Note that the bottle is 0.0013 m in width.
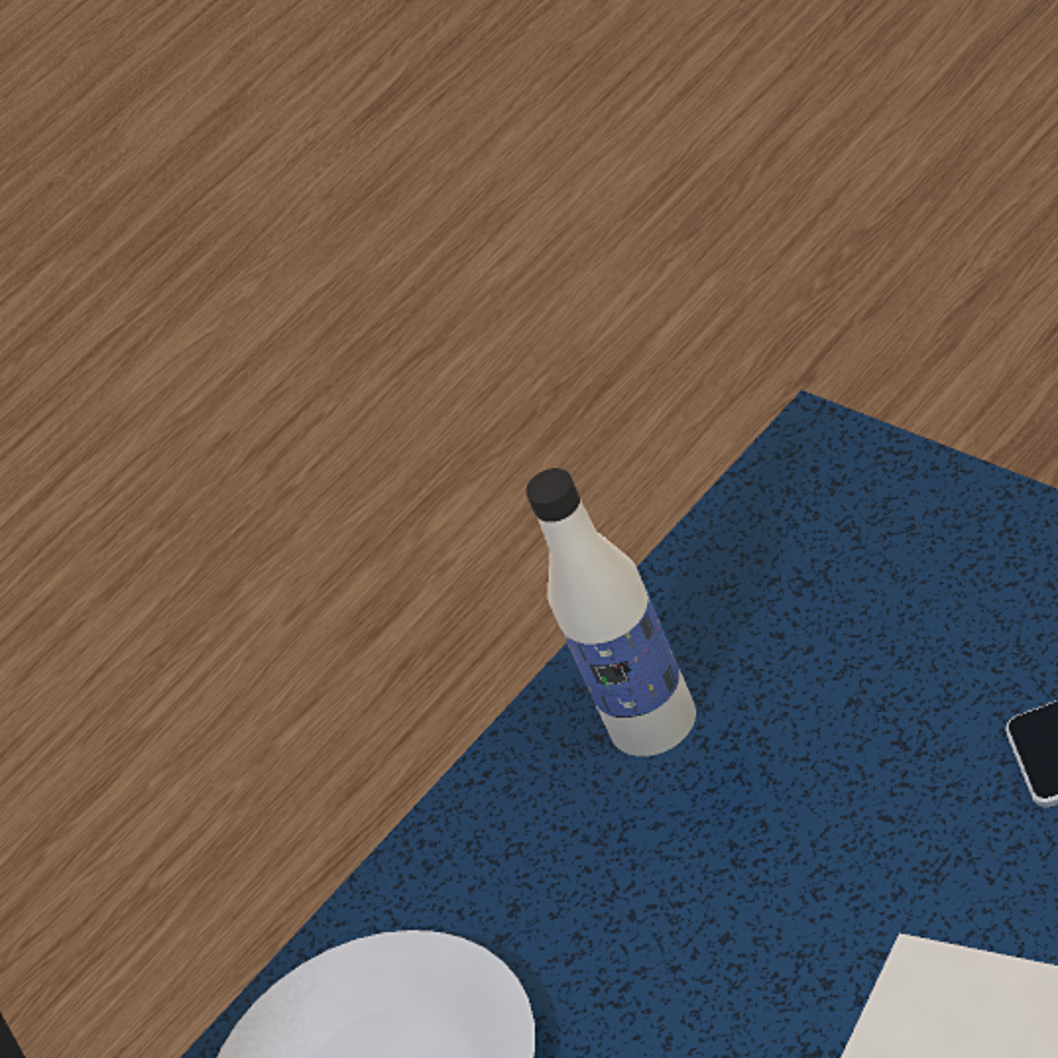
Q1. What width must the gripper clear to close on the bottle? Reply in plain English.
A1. That 0.0013 m doesn't fit this picture. I'd estimate 0.06 m.

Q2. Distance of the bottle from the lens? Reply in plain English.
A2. It's about 2.09 m away.

